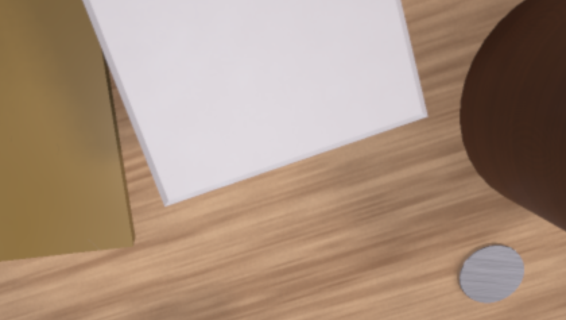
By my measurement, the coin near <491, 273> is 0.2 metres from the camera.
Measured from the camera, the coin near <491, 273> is 0.2 metres away.
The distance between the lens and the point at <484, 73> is 0.17 metres.
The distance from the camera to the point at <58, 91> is 0.147 metres.
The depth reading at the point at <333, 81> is 0.108 metres.
